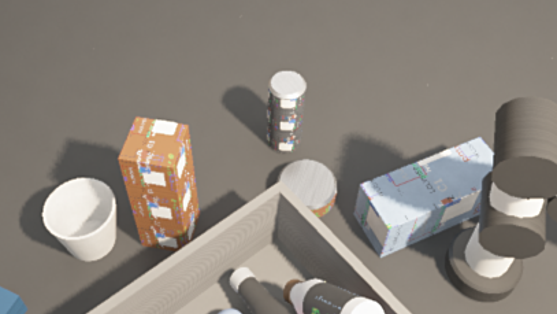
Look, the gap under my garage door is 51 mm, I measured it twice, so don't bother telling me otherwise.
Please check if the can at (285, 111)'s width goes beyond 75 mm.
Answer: No
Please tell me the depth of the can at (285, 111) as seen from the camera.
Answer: 911 mm
